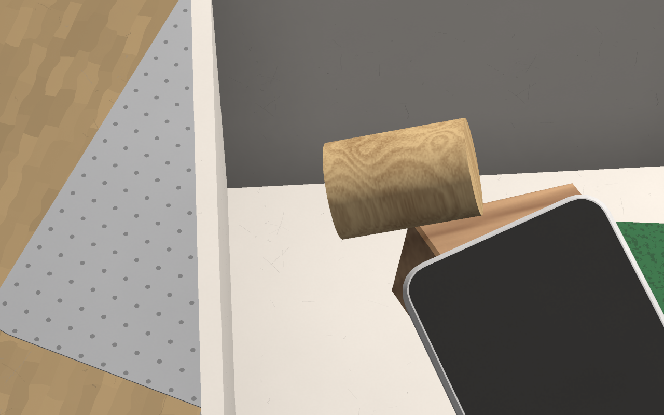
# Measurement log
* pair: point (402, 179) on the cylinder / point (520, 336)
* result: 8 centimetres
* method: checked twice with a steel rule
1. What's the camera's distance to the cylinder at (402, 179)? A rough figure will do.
Depth: 82 centimetres.
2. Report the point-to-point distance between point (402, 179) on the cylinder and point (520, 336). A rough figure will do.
According to the information above, 8 centimetres.
